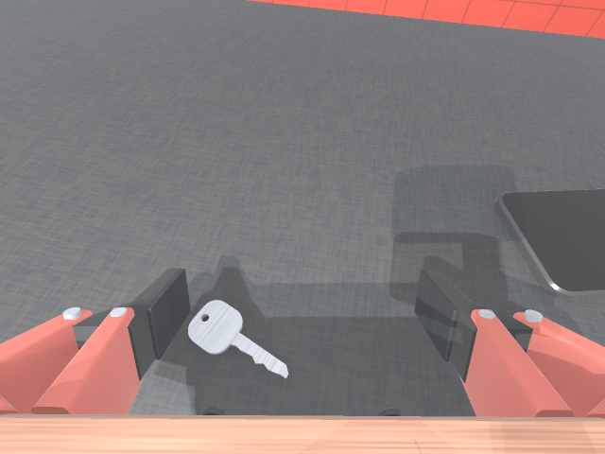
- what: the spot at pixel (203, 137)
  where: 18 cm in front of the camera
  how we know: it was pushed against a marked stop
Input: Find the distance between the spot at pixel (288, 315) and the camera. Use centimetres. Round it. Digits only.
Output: 12
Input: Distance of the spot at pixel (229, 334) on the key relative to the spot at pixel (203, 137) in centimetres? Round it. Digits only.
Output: 12
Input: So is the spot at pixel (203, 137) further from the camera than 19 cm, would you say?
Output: no
